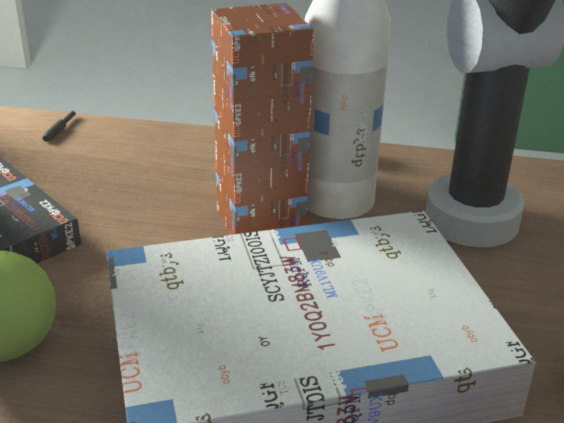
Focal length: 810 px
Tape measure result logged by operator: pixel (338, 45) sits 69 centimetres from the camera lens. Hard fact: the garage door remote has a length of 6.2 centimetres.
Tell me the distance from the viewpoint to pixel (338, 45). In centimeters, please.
69 centimetres
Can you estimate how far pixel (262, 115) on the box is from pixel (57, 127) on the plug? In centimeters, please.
33.4 centimetres
